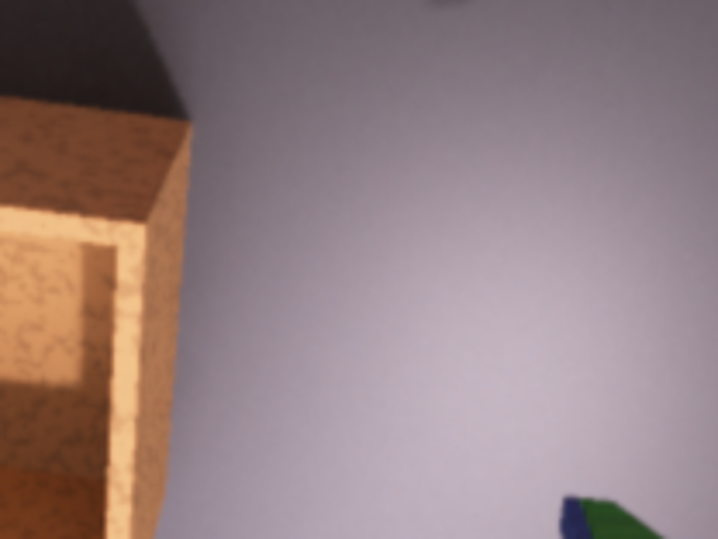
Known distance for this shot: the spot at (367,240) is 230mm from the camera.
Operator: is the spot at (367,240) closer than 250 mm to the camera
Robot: yes
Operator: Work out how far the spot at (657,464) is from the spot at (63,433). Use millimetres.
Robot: Straight line: 135 mm.
